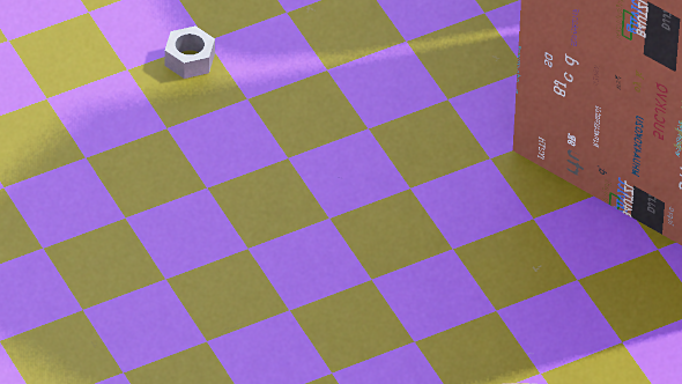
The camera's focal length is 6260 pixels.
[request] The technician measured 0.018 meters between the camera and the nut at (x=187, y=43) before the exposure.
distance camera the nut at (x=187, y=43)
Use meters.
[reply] Roughly 1.78 meters. The 0.018 meters figure must have the wrong number or unit.
